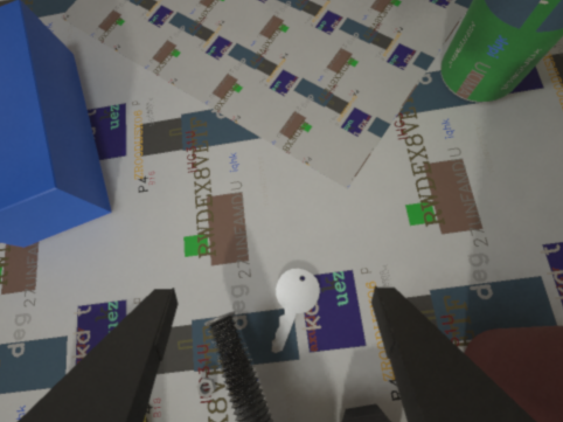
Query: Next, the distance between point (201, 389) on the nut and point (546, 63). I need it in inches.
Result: 13in
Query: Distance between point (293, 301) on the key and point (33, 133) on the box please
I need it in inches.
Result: 7in
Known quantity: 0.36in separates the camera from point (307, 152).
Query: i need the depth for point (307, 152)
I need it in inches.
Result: I think there's been a mix-up: it looks like 10in, not 0.36in.
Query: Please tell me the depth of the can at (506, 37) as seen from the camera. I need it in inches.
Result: 7in
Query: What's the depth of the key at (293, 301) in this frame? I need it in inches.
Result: 9in
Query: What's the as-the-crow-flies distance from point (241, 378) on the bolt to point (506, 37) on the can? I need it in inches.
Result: 9in
